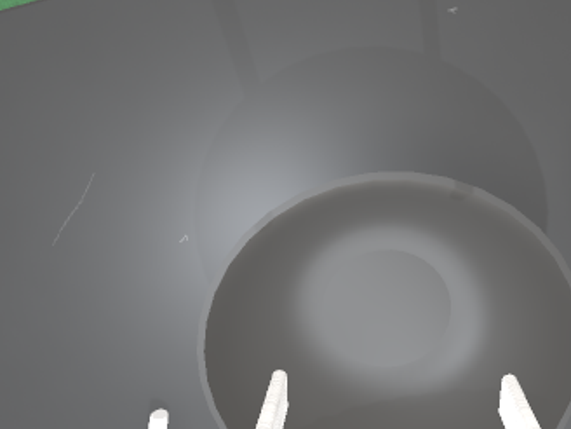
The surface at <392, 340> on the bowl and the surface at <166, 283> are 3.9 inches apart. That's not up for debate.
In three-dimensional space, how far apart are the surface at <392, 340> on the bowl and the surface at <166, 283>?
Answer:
3.9 inches
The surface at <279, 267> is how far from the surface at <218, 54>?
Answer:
3.3 inches
